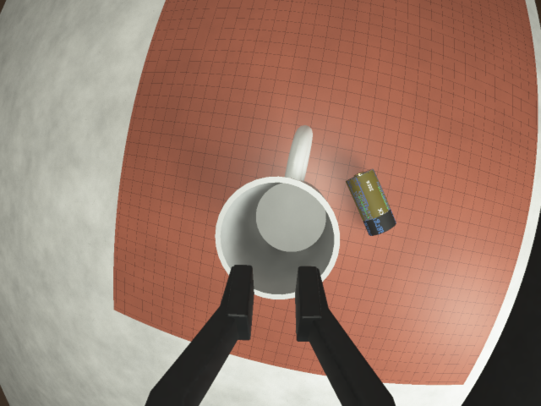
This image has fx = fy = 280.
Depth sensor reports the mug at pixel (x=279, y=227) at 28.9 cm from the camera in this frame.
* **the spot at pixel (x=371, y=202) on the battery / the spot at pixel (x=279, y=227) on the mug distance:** 9.8 cm
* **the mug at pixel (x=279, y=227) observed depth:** 28.9 cm
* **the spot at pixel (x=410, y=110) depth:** 26.2 cm
